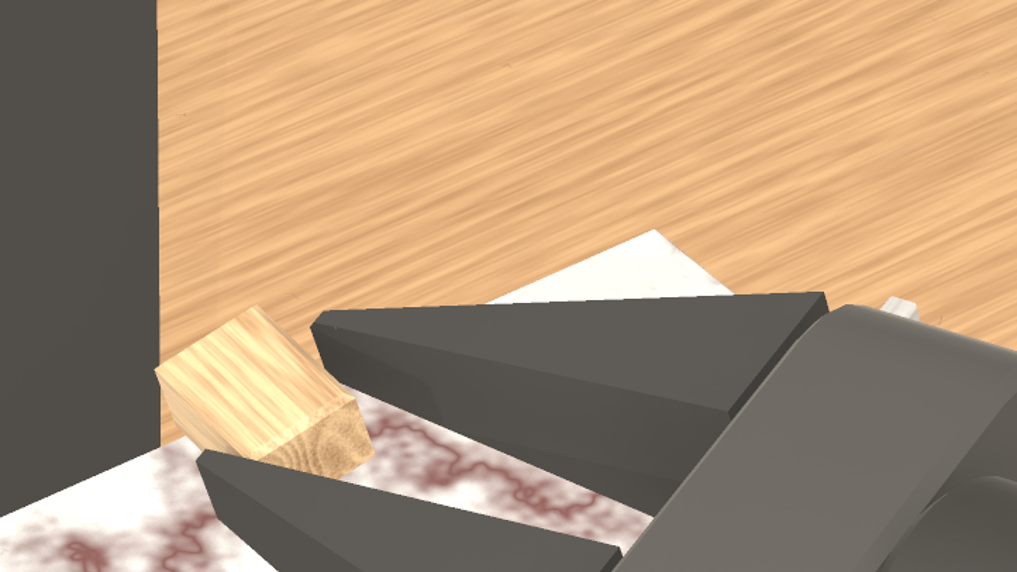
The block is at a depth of 1096 millimetres.
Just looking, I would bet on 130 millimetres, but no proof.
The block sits 1096 millimetres from the camera.
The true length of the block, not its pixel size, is 37 millimetres.
